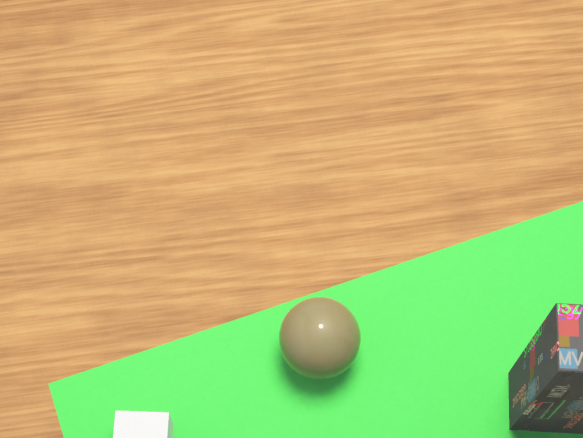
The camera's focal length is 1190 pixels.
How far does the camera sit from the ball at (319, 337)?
799 mm.
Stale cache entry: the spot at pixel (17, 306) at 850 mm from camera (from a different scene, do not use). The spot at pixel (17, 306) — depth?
865 mm.
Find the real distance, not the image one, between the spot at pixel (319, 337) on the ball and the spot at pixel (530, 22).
331 mm.
